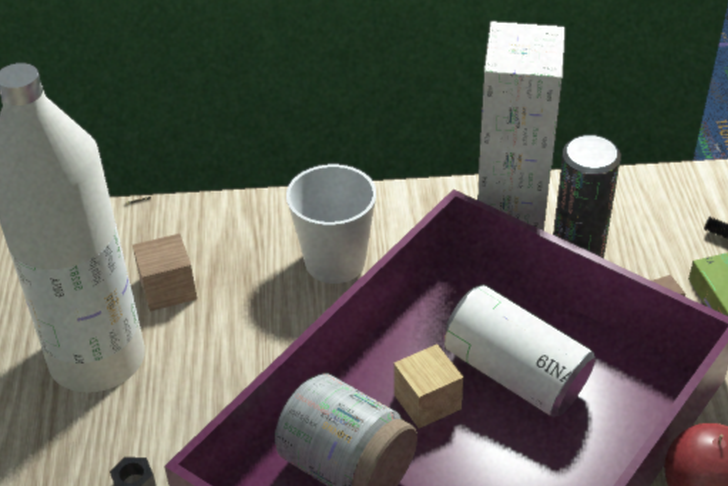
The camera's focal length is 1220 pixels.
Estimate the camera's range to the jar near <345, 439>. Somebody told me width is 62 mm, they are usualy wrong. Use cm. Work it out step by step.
Physical span ≈ 7.8 cm
Edges: (320, 481), (370, 398)
Span in pixels = √((370 − 320)² + (481 − 398)²) = 97 px
Depth = focal length × physical span / span in pixels = 1220 × 7.8 / 97 = 98.1 cm
